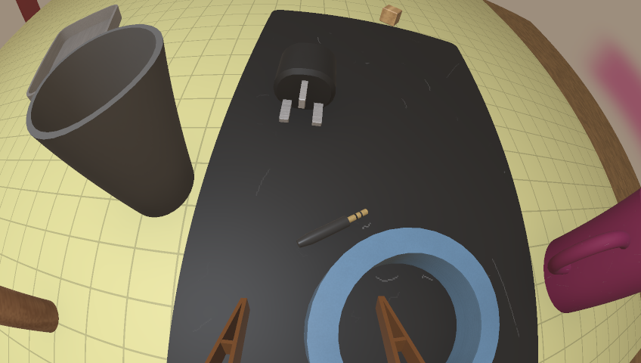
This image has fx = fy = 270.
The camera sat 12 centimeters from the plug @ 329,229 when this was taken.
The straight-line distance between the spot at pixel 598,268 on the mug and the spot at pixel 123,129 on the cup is 22 centimeters.
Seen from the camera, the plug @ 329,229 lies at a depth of 12 centimeters.
